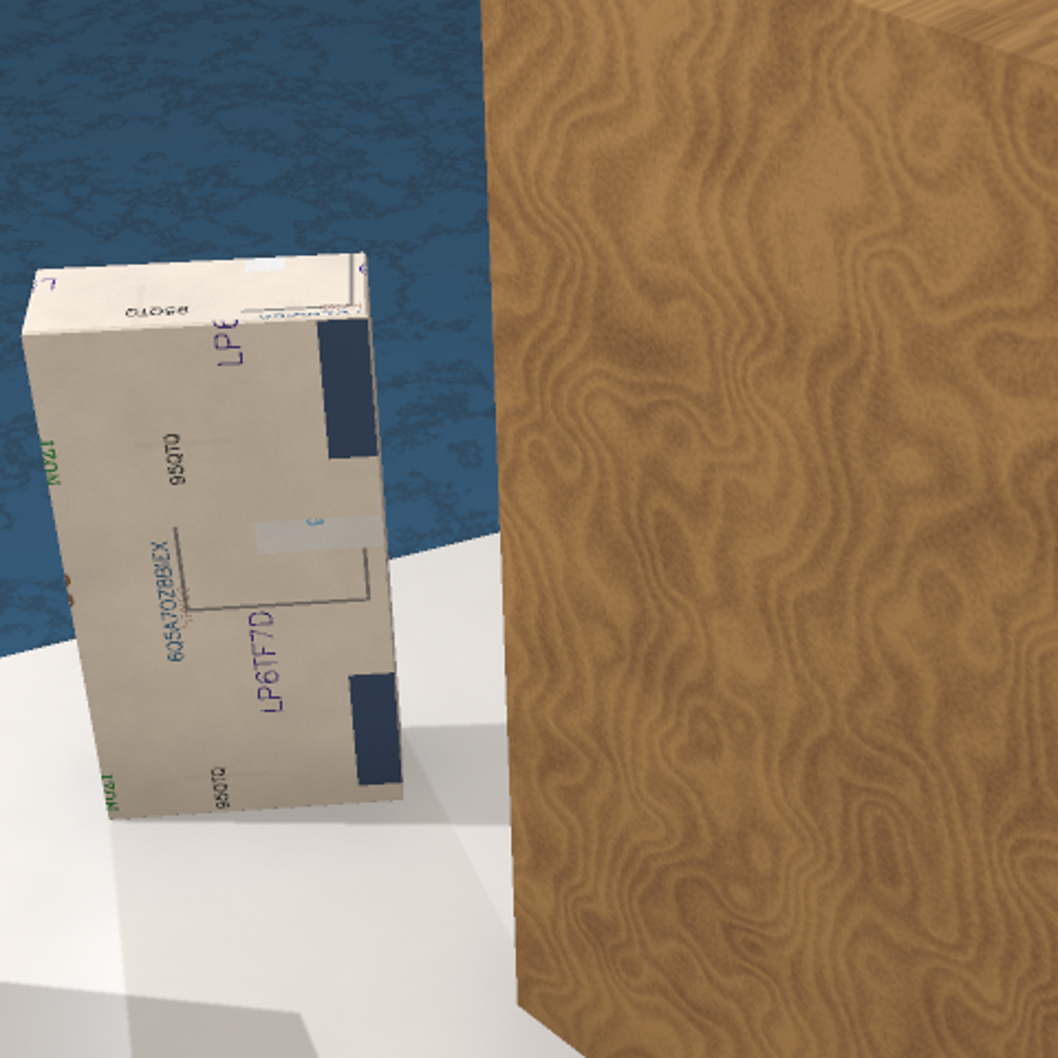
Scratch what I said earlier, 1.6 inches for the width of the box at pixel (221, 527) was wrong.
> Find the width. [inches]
3.8
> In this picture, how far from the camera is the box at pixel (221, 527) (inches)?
24.8
